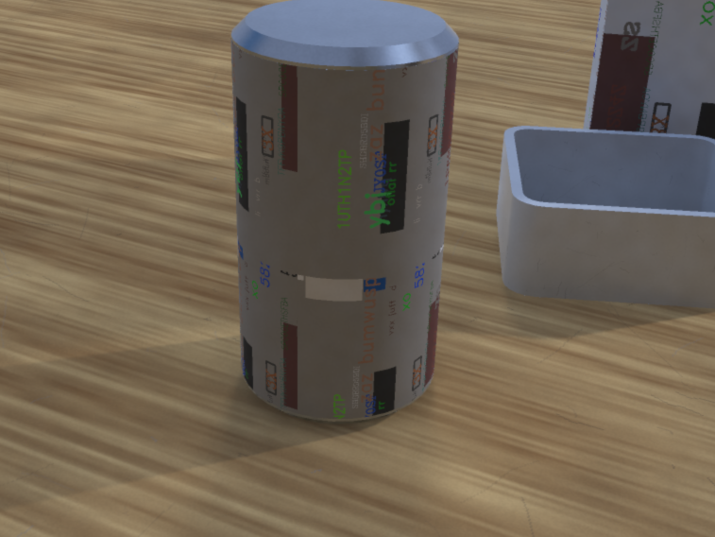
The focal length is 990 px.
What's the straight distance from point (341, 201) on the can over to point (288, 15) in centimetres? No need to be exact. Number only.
6
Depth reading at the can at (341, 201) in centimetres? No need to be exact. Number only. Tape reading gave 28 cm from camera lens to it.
28
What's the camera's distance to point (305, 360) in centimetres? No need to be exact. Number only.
31
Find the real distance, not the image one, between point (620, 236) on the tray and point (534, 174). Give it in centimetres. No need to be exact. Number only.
9
